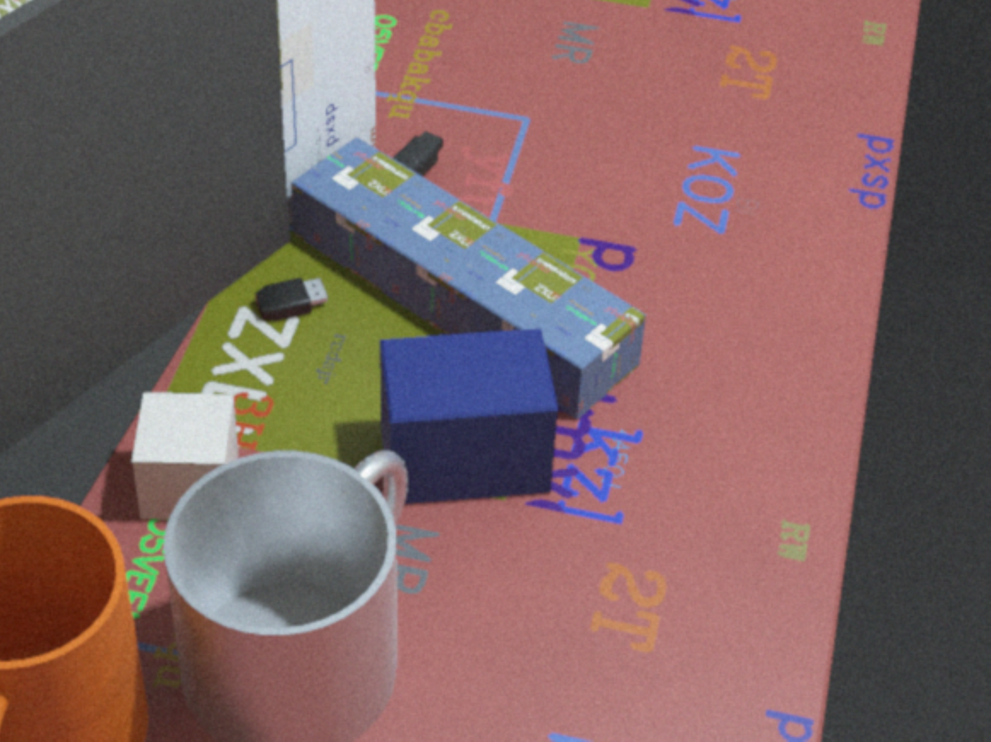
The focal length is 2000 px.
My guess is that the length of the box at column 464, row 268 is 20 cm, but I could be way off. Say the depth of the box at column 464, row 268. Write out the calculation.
Real size ≈ 19.4 cm
Edges: (310, 169), (625, 376)
Size in pixels = sqrt((625 - 310)^2 + (376 - 169)^2) = 377 px
Depth = focal length * real size / size in pixels = 2000 * 19.4 / 377 = 102.9 cm
